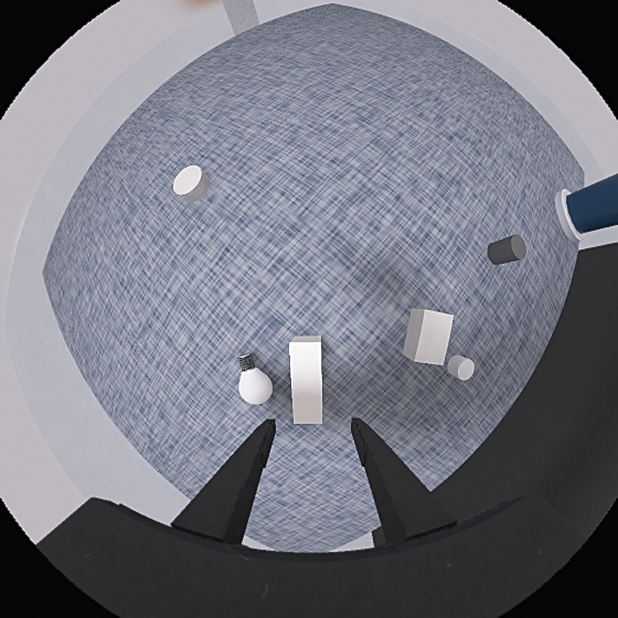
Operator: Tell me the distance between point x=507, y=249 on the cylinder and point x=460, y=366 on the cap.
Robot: Around 12.5cm.
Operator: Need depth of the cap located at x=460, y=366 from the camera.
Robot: 17.3cm from the camera.
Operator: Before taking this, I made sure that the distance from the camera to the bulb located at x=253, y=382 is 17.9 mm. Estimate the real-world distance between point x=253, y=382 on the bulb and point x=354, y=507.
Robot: It comes to 21.9cm.
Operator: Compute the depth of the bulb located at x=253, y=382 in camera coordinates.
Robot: I think there's been a mix-up: it looks like 17.9cm, not 17.9 mm.
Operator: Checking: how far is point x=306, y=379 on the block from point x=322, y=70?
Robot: Close to 40.3cm.
